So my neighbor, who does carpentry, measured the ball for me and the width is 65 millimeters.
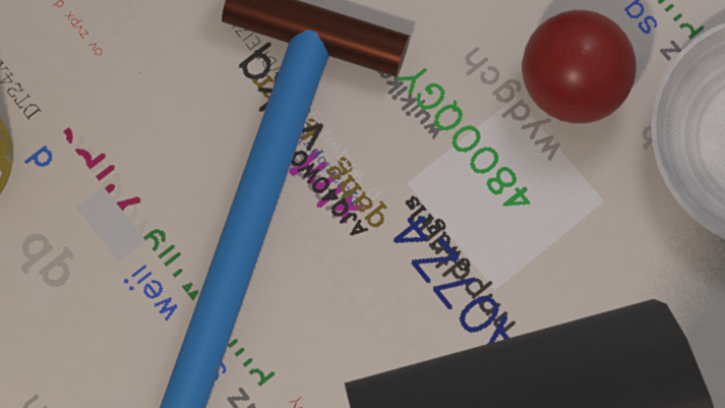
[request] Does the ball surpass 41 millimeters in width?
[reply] Yes.
